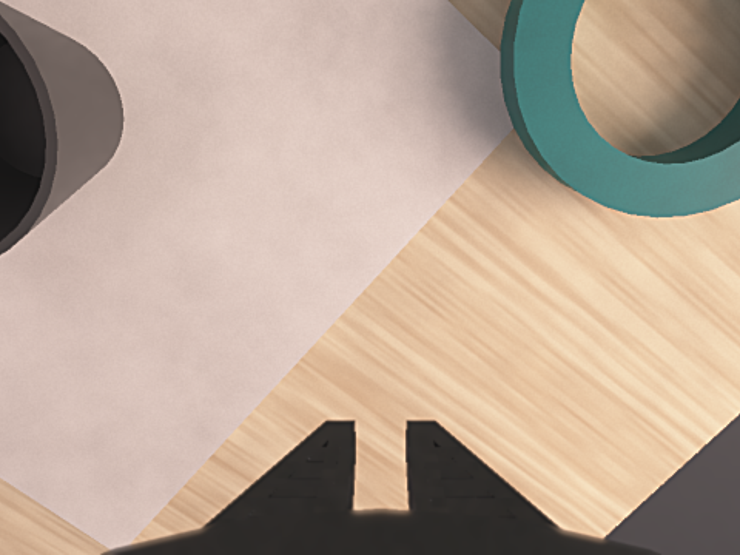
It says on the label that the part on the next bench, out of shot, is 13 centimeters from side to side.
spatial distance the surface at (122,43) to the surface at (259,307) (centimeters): 11
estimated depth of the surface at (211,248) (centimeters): 26
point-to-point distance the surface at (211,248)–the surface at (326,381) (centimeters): 7
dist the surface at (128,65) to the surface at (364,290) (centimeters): 12
